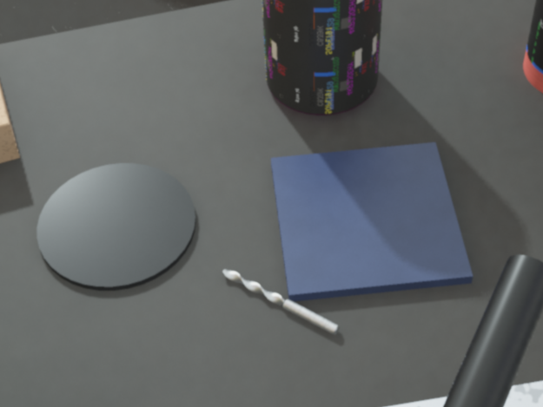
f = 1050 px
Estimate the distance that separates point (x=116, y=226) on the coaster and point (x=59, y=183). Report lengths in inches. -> 2.2
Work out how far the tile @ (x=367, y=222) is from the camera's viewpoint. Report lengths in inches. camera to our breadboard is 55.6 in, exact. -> 23.8
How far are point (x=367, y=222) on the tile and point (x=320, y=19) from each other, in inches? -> 4.8
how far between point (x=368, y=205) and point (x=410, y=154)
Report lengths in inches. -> 1.9
